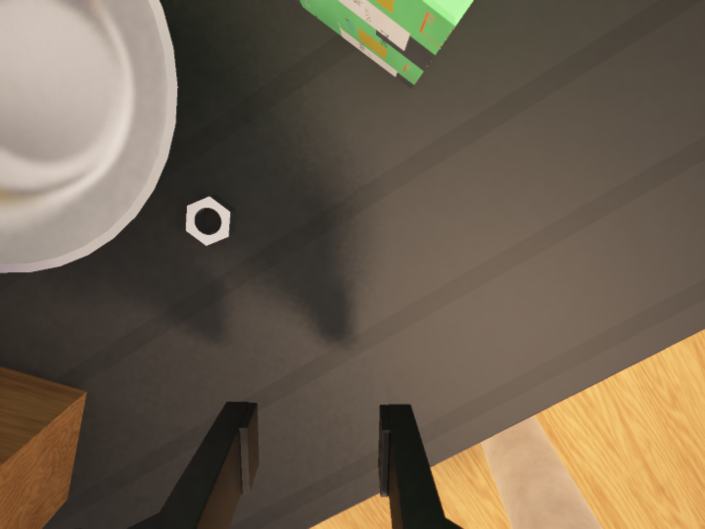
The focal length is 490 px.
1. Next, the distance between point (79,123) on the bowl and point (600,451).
1.027 metres.
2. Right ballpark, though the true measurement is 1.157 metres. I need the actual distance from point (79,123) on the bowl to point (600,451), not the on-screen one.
1.157 metres.
